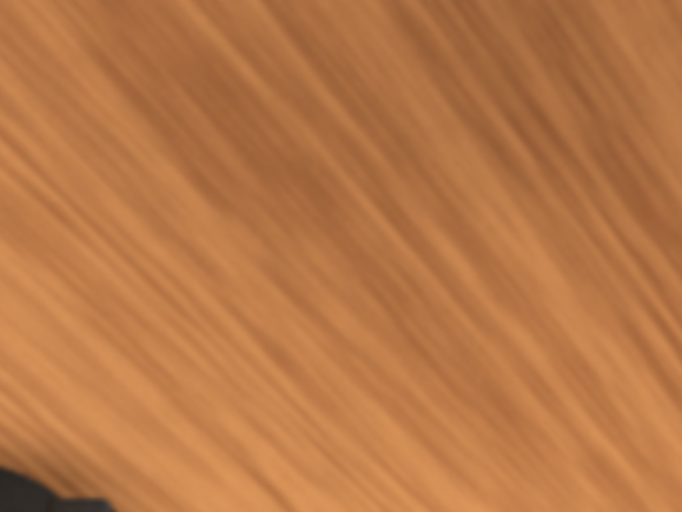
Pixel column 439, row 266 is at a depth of 0.206 m.
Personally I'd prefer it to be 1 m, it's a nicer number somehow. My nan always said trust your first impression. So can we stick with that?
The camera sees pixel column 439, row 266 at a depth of 0.206 m.
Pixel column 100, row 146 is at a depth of 0.184 m.
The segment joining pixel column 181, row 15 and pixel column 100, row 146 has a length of 0.024 m.
